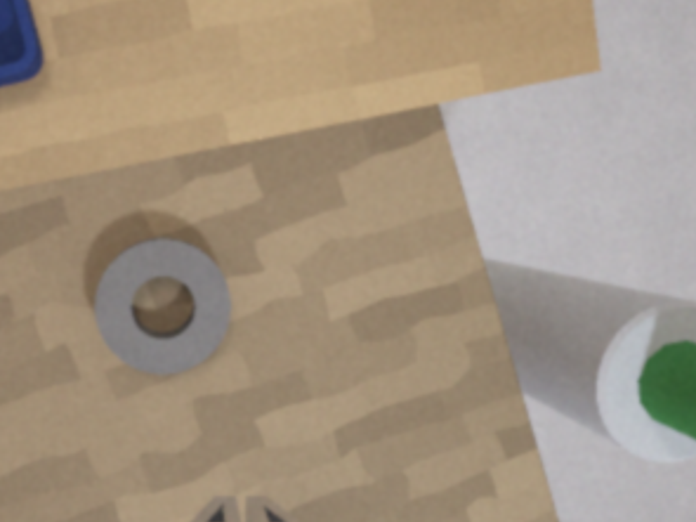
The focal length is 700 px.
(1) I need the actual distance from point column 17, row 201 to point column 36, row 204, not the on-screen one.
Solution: Measured in 3D, the distance from point column 17, row 201 to point column 36, row 204 is 0.9 cm.
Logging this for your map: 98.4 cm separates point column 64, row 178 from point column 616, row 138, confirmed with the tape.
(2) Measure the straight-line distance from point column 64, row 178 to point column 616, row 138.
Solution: The segment joining point column 64, row 178 and point column 616, row 138 has a length of 98.4 cm.
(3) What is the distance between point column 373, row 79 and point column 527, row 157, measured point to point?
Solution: In the real scene, point column 373, row 79 and point column 527, row 157 are separated by 78.4 cm, point to point.
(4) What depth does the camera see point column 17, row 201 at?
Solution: The range from the camera to point column 17, row 201 is 33.3 cm.
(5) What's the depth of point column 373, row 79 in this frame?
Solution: Point column 373, row 79 is at a depth of 37.7 cm.
